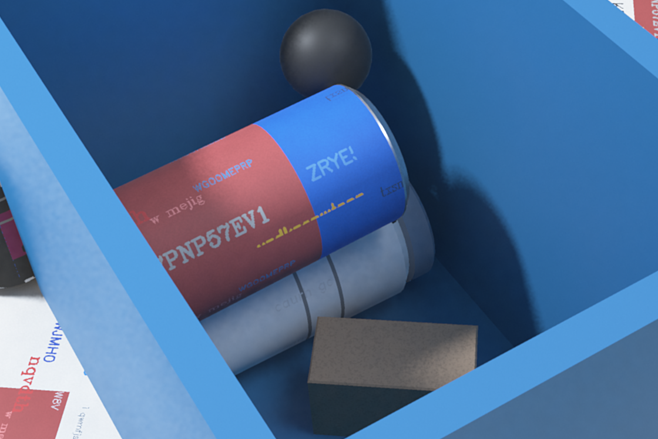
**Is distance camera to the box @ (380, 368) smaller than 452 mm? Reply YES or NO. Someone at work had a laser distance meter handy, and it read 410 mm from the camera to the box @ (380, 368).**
YES.

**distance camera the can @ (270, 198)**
376 mm.

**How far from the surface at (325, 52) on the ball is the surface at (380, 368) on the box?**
110 mm.

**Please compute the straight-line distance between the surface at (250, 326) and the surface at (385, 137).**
84 mm.

